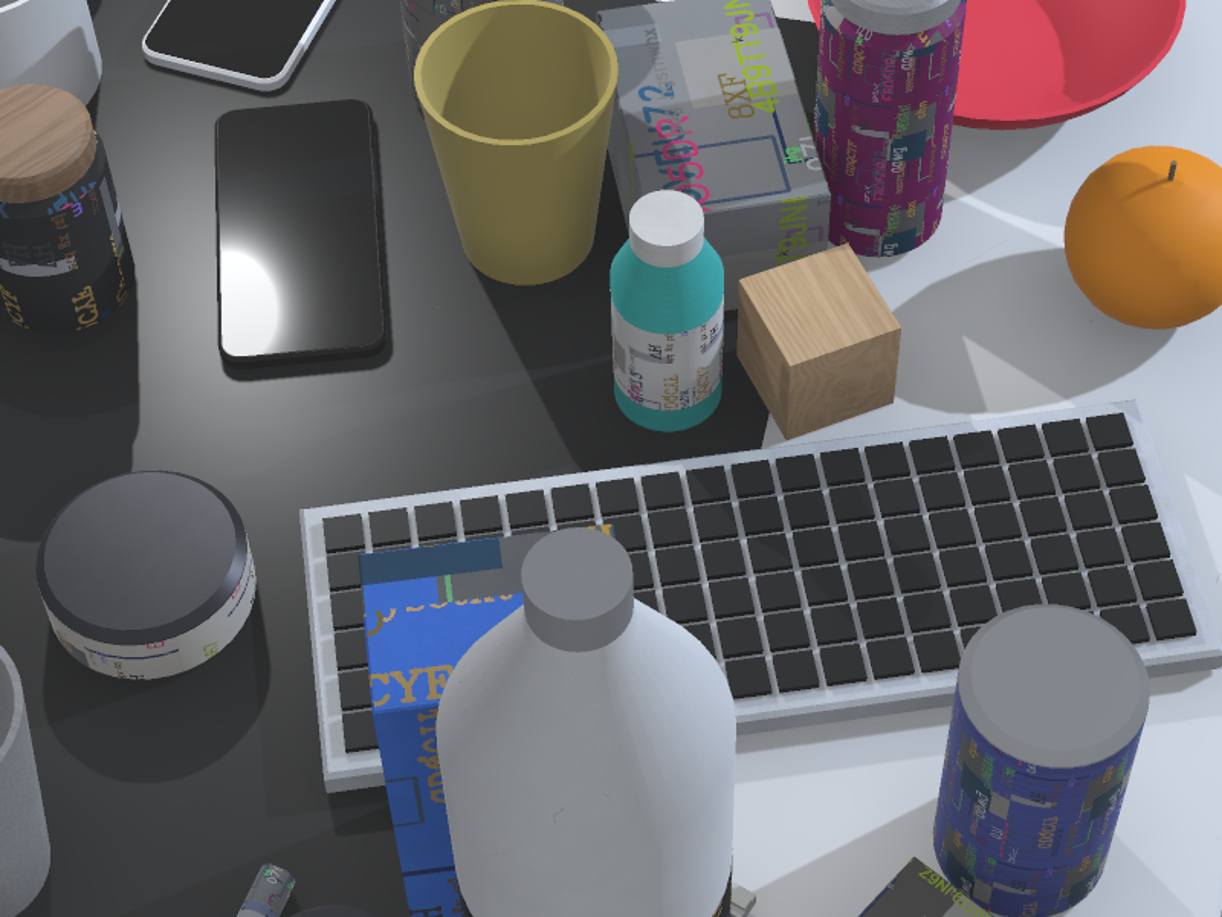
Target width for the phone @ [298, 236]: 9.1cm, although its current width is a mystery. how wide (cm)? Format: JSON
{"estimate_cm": 7.3}
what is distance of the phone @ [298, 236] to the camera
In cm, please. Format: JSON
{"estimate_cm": 117.4}
